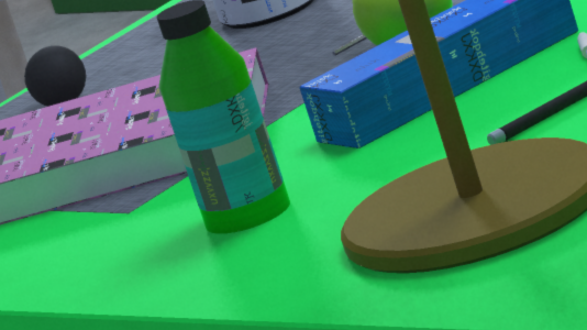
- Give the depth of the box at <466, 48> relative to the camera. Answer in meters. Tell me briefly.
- Looks like 2.39 m.
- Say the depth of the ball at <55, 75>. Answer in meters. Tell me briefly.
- Looks like 2.61 m.
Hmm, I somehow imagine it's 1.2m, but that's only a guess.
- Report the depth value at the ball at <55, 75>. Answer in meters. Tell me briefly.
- Somewhere near 2.61 m.
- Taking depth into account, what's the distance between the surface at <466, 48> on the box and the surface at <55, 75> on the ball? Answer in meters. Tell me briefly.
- About 0.35 m, straight-line.
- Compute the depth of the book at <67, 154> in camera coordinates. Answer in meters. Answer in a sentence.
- The depth is 2.43 m.
